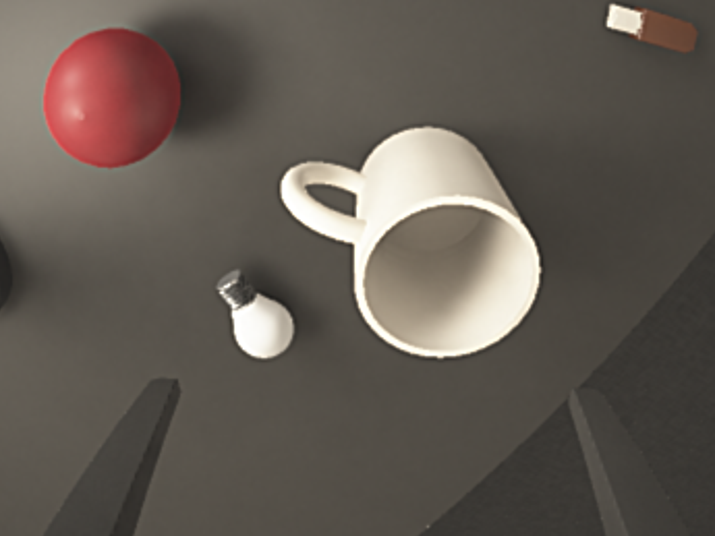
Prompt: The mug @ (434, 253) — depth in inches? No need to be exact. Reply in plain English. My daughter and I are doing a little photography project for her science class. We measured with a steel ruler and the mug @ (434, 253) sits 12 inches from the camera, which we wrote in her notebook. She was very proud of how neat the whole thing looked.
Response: You said it's 12 inches.

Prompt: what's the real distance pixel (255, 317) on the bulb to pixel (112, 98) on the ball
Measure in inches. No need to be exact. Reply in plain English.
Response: Straight line: 6 inches.

